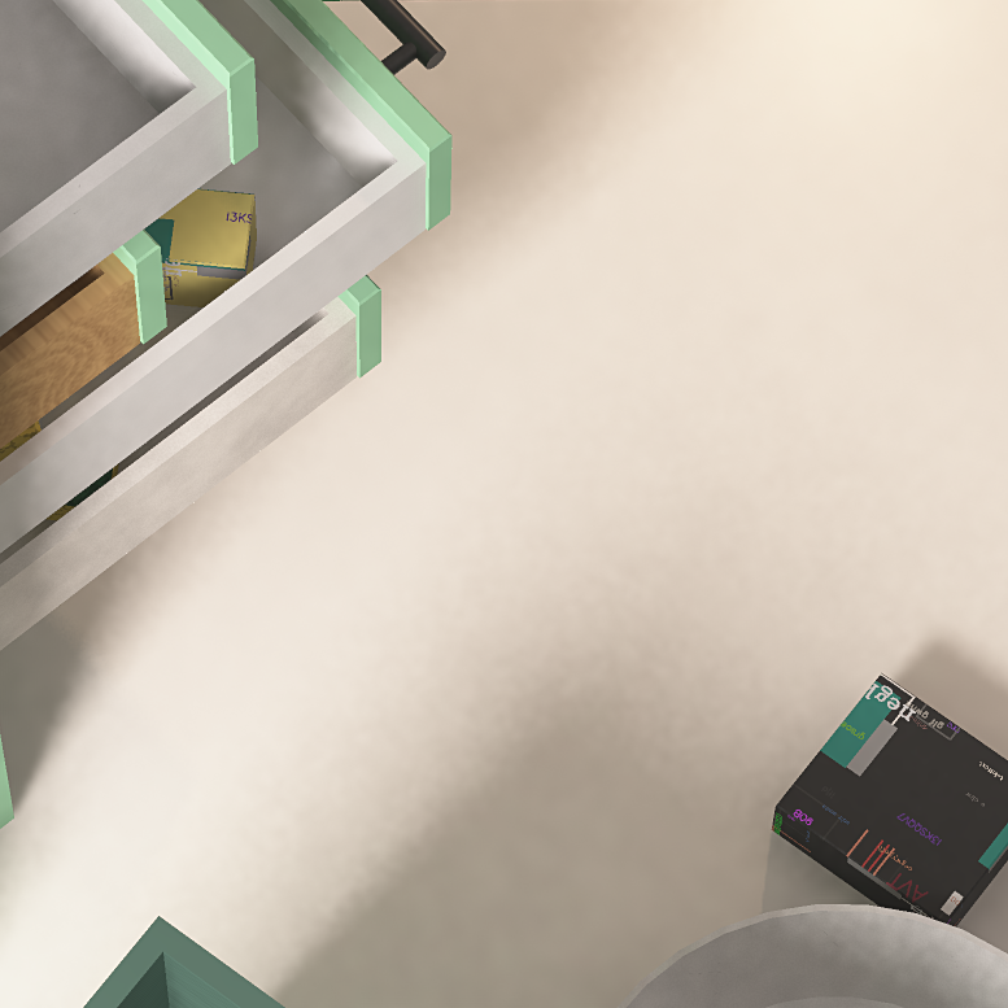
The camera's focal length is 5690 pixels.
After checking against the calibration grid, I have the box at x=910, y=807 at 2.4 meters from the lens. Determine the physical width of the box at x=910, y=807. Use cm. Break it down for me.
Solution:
Distance from the camera ≈ 240.0 cm (from the question)
Endpoints: (823, 747), (997, 871)
Size in pixels = √((997 - 823)² + (871 - 747)²) = 214 px
Physical size = distance from the camera · size in pixels / focal length = 240.0 · 214 / 5690 = 9.0 cm
